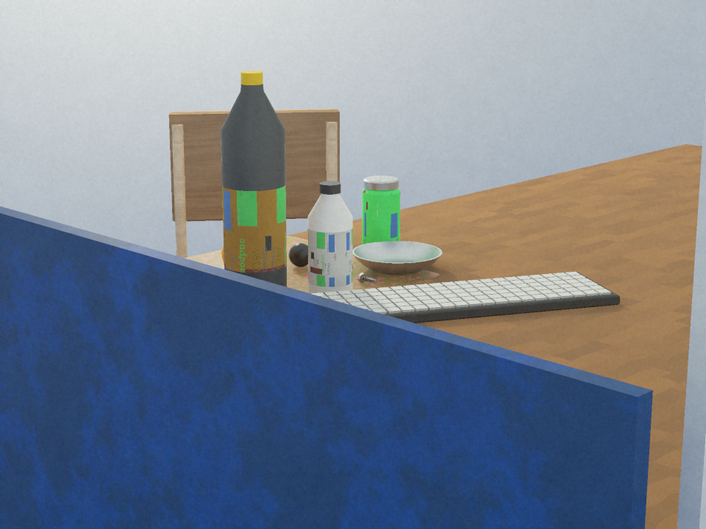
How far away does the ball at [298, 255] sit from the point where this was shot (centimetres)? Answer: 207cm
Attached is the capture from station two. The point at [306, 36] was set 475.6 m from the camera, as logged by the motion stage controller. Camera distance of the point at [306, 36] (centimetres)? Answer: That 475.6 m doesn't fit this picture. I'd estimate 475.6cm.
